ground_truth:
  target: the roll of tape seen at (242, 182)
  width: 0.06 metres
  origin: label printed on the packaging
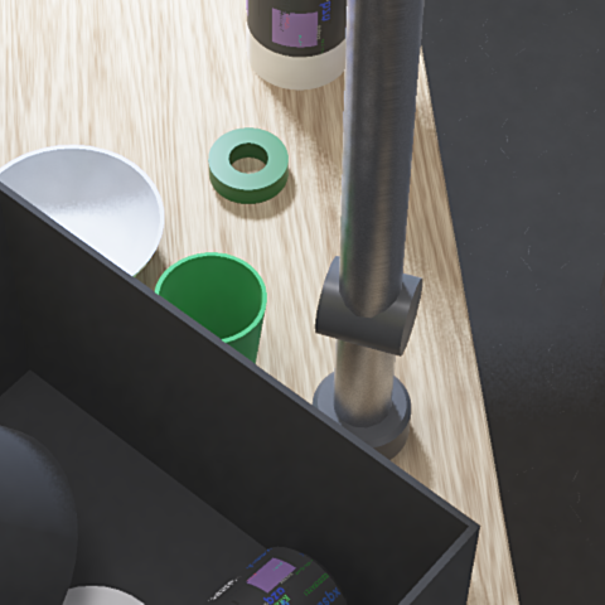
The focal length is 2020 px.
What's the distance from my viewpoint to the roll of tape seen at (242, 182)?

Depth: 1.52 metres.

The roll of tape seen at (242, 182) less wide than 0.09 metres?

Yes

